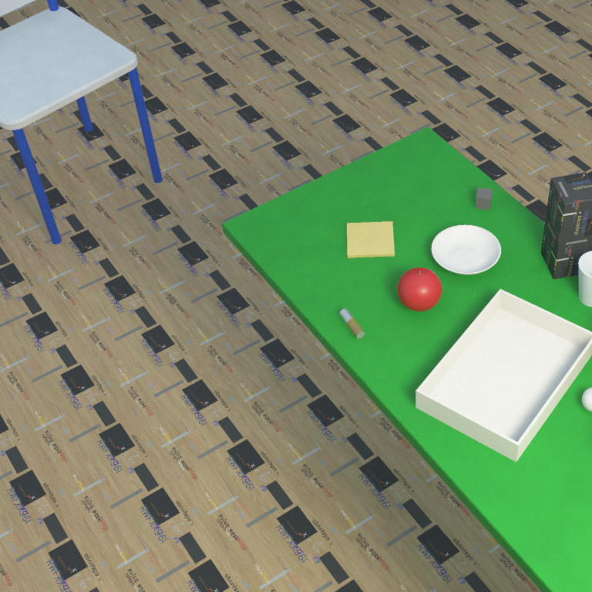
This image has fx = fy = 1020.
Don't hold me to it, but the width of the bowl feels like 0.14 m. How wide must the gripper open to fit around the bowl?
0.13 m.
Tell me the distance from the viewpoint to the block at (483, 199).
2.09 m.
